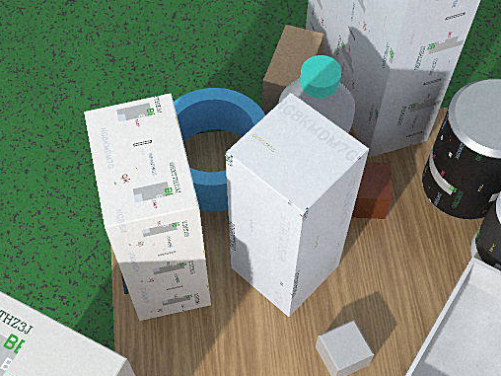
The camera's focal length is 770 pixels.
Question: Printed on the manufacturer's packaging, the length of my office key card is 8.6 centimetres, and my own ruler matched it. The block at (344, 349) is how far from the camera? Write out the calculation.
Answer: Actual size ≈ 3.9 cm
Endpoints: (322, 360), (365, 339)
Apparent size = √((365 - 322)² + (360 - 339)²) = 48 px
Distance from the camera = focal length × actual size / apparent size = 770 × 3.9 / 48 = 62.6 cm
